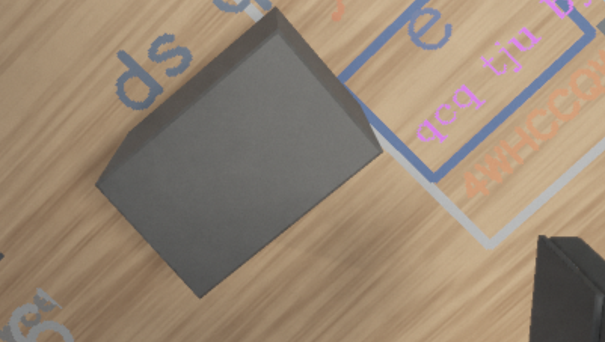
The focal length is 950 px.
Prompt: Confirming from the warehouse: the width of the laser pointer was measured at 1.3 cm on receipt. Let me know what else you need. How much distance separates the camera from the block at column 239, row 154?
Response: 23 cm

